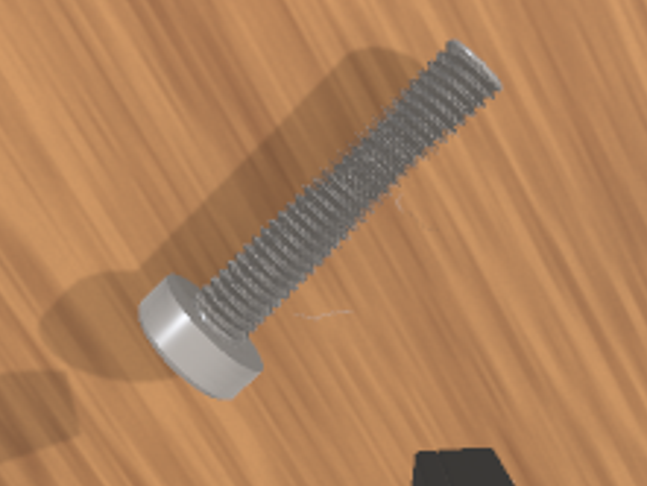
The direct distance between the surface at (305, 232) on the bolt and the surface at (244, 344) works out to 2 centimetres.
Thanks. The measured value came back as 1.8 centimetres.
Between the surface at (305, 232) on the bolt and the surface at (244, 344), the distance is 1.8 centimetres.
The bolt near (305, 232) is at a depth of 11.6 centimetres.
